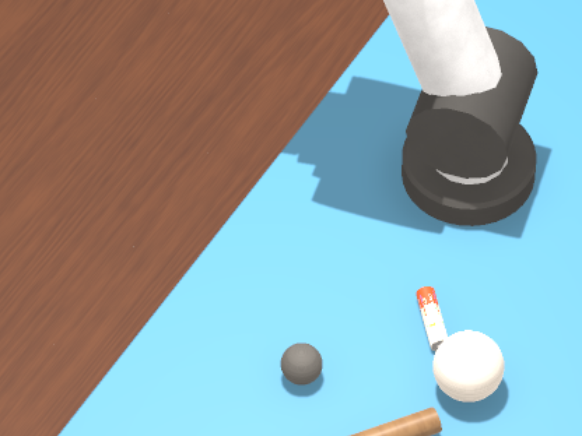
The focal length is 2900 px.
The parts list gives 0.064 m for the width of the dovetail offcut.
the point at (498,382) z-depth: 2.7 m
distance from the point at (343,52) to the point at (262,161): 0.2 m
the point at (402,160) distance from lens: 2.9 m
